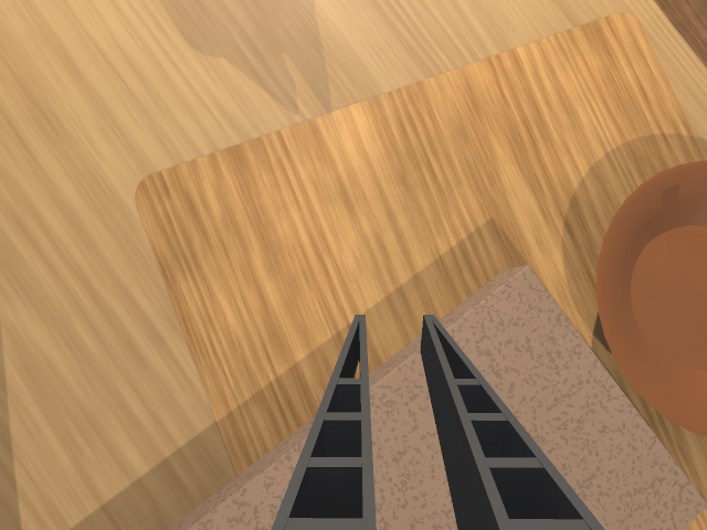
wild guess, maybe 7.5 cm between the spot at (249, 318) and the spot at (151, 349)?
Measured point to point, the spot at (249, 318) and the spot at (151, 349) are 4.9 cm apart.
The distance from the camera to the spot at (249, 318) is 19.1 cm.
